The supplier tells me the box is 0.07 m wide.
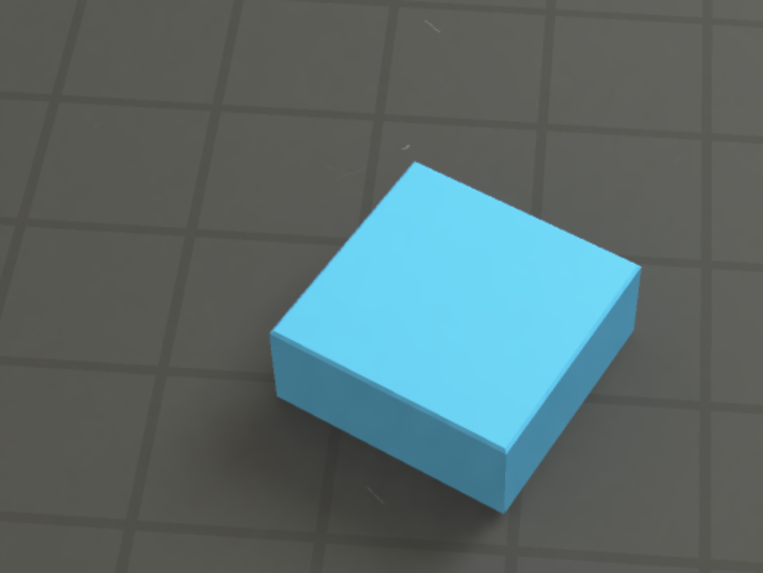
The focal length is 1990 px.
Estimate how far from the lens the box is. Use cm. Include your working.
True span = 7.0 cm, as given
Endpoints: (329, 263), (585, 397)
Span in pixels = √((585 - 329)² + (397 - 263)²) = 289 px
Distance from the camera = focal length · true span / span in pixels = 1990 · 7.0 / 289 = 48.2 cm
